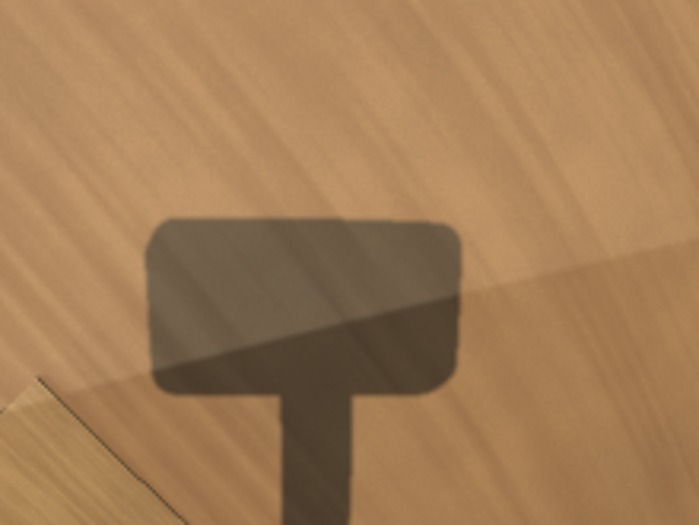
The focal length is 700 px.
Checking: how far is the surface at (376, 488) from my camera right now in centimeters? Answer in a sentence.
Measured from the camera, the surface at (376, 488) is 16.1 cm away.
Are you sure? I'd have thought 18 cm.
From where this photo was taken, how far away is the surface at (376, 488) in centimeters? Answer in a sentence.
Measured from the camera, the surface at (376, 488) is 16.1 cm away.
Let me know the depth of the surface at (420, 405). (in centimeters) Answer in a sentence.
The distance between the lens and the surface at (420, 405) is 15.9 cm.
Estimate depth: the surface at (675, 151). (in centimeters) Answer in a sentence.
Relative to the camera, the surface at (675, 151) sits at a depth of 16 cm.
